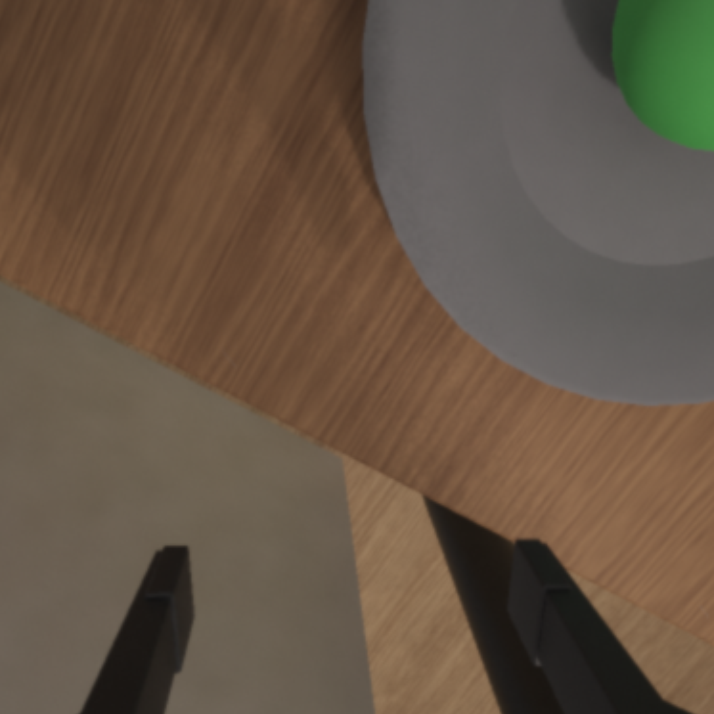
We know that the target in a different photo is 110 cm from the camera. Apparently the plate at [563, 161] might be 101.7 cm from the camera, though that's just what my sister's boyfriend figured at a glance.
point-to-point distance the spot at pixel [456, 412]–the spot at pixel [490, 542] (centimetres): 56.3
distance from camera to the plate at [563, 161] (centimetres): 22.2
